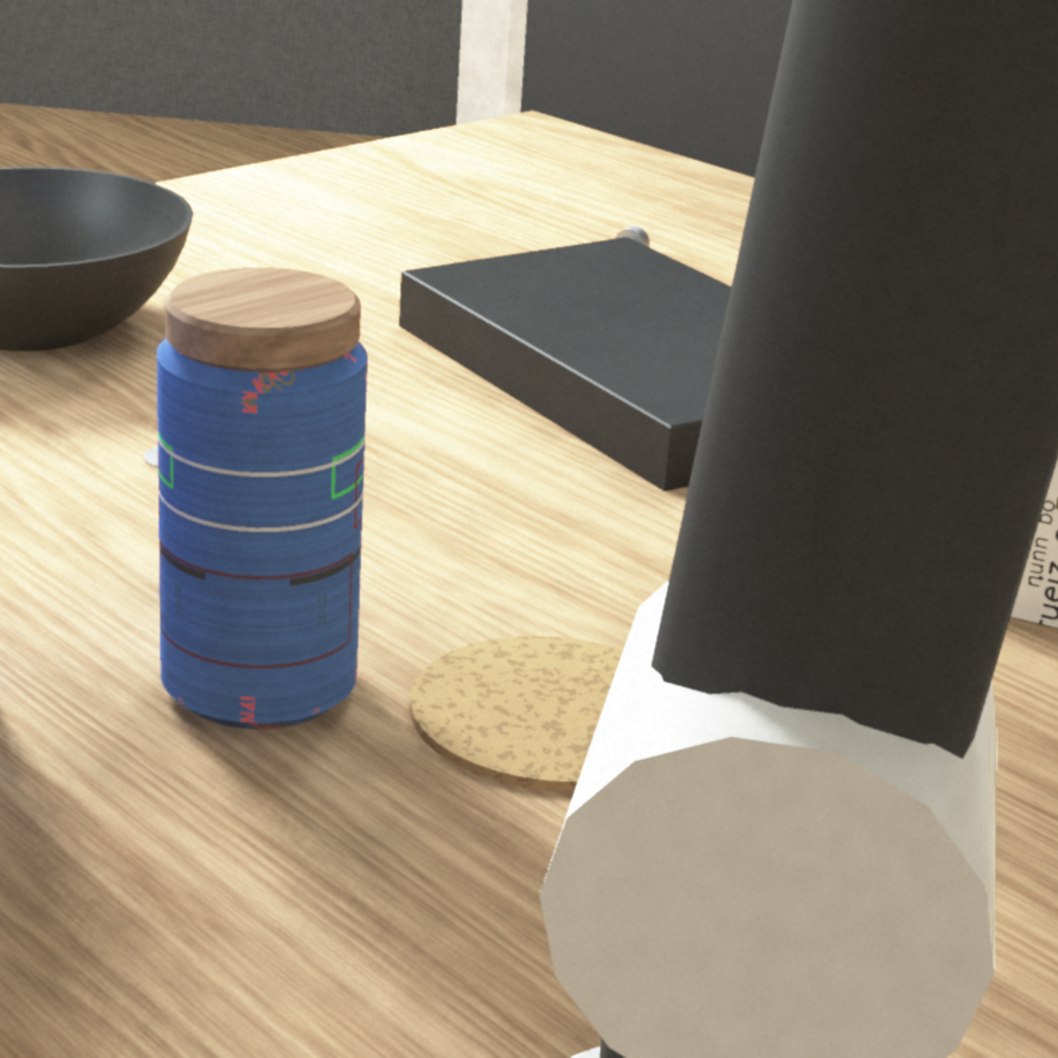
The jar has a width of 2.7 in.
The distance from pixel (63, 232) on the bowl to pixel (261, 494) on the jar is 19.4 in.
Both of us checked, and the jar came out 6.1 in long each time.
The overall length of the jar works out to 6.1 in.
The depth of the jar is 27.1 in.
